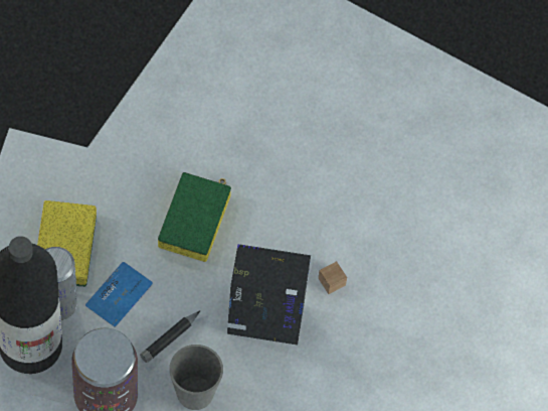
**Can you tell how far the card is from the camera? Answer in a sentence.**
The card sits 3.55 m from the camera.

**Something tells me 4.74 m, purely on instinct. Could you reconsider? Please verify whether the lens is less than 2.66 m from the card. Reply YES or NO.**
NO

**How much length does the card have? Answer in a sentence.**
The true length of the card, not its pixel size, is 0.08 m.

